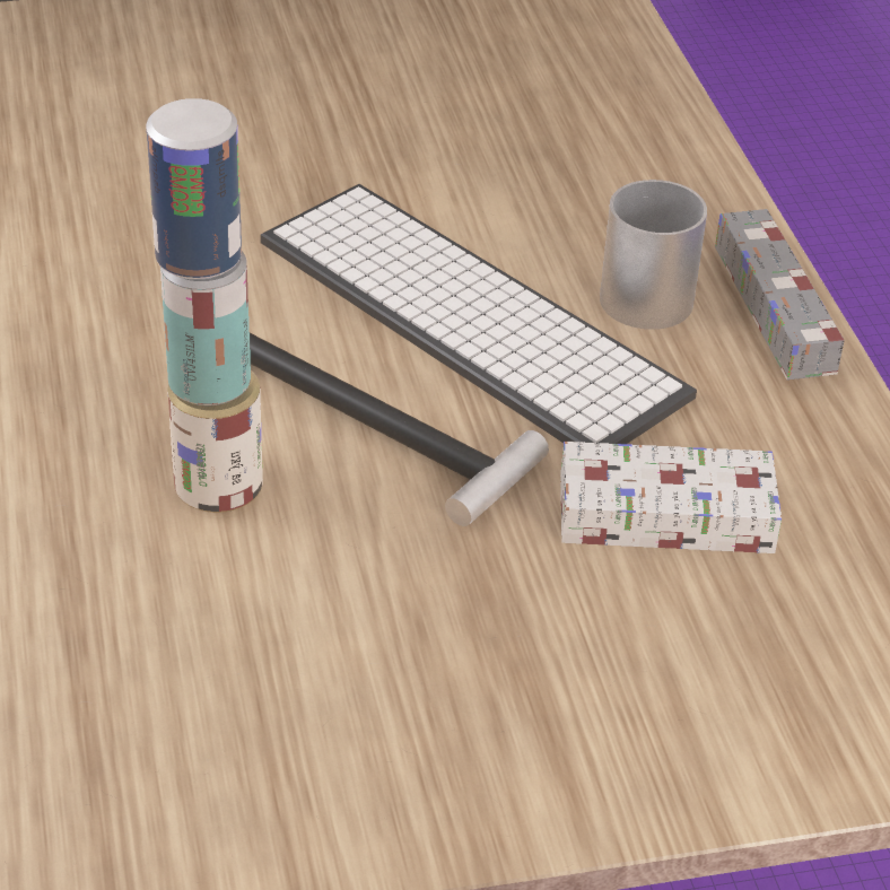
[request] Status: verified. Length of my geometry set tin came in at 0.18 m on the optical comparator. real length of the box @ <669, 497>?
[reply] Approximately 0.17 m.
